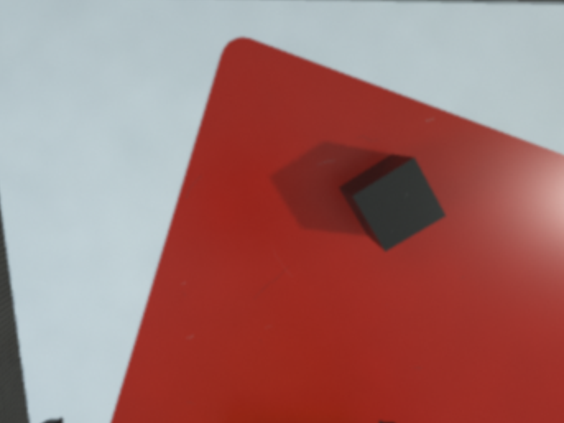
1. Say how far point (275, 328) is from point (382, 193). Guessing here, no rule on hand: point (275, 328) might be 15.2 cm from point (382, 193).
Approx. 11 cm
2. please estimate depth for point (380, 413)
Approx. 28.3 cm
